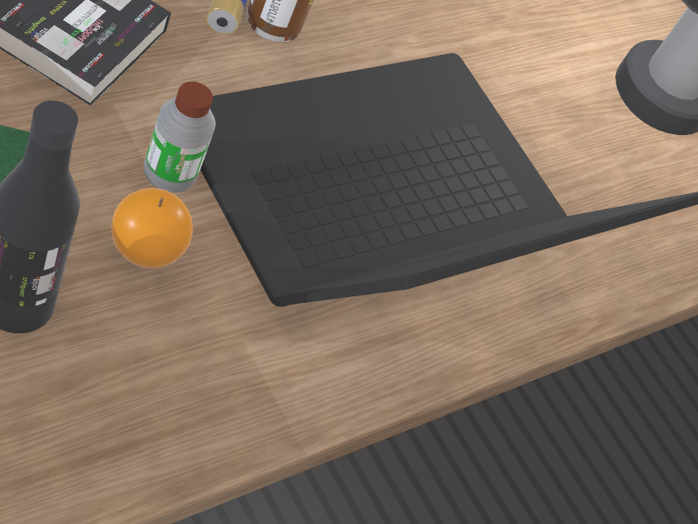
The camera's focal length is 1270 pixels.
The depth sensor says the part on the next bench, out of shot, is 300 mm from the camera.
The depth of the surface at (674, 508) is 2017 mm.
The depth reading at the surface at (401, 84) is 1305 mm.
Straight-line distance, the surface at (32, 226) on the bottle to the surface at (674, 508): 1403 mm.
